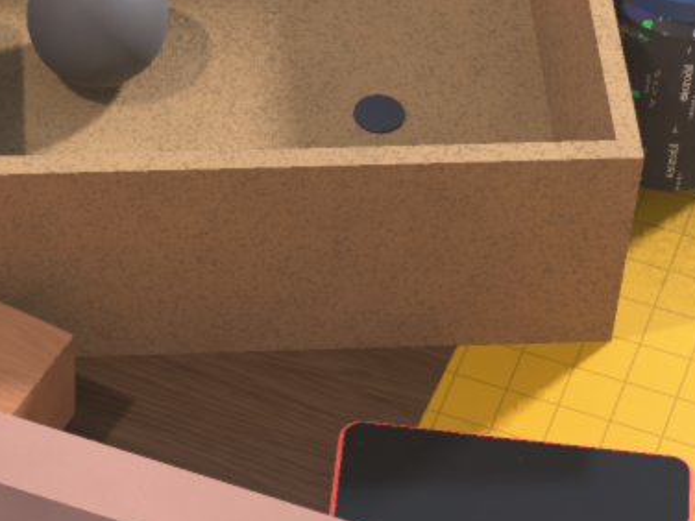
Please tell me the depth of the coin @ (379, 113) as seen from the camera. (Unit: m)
Maybe 1.6 meters.
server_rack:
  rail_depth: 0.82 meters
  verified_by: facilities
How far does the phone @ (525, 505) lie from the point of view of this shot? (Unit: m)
About 1.45 meters.
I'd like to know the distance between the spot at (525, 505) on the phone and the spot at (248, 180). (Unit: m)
0.18 meters
